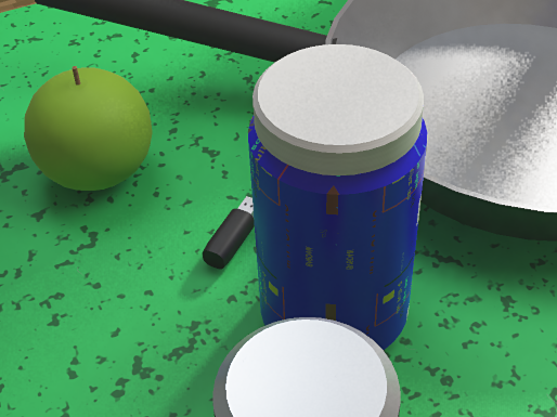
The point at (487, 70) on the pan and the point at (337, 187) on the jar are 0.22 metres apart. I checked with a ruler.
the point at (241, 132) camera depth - 0.45 metres
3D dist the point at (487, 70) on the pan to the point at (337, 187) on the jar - 0.22 metres
